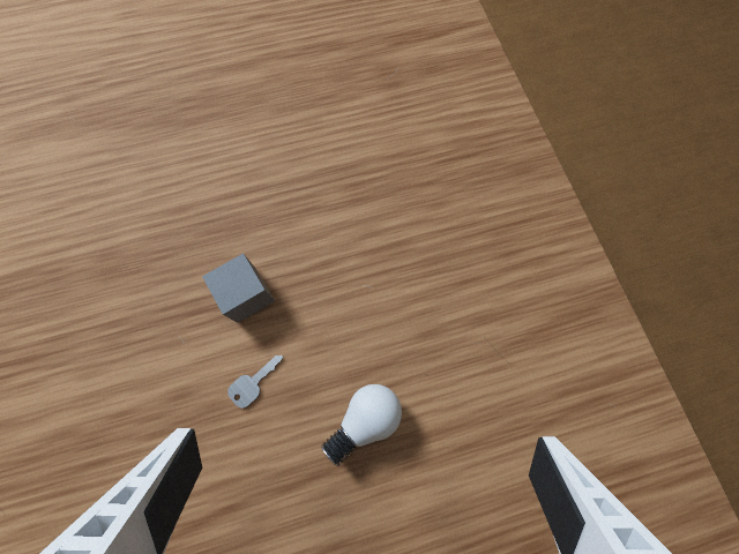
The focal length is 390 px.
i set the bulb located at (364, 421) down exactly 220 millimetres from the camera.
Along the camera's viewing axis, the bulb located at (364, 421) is 220 millimetres out.
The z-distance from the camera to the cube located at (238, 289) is 244 millimetres.
